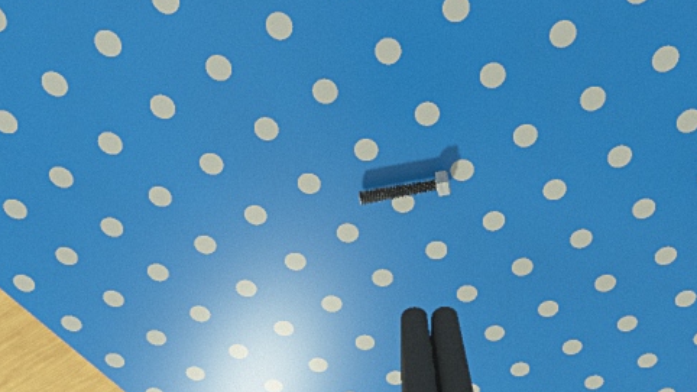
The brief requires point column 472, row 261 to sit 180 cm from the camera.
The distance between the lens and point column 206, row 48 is 15 cm.
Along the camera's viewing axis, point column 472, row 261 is 18 cm out.
